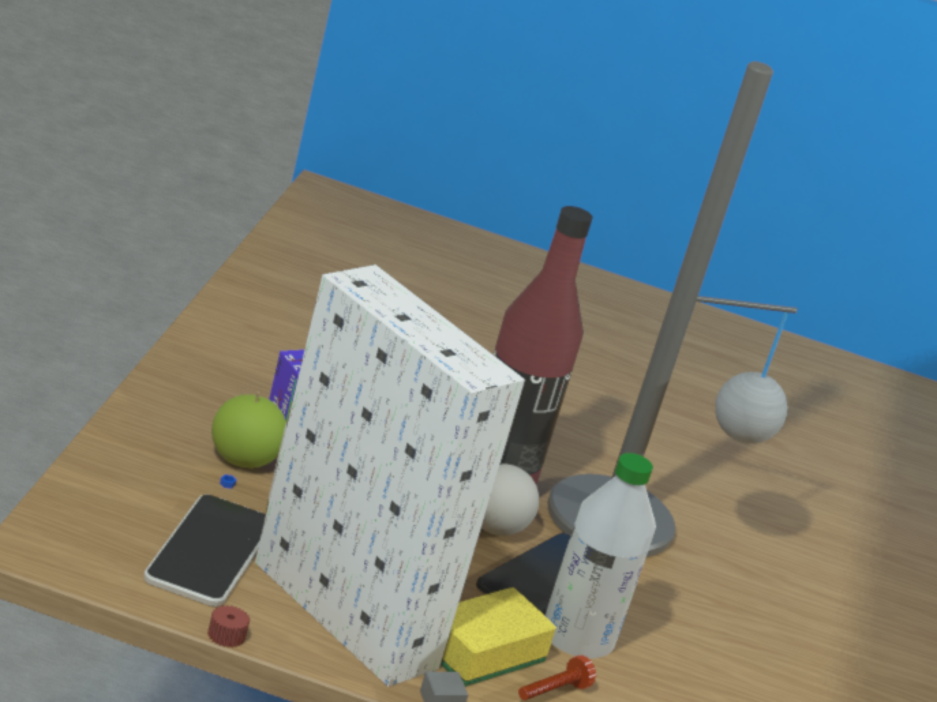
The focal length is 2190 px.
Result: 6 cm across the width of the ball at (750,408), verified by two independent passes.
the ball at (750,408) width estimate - 6 cm
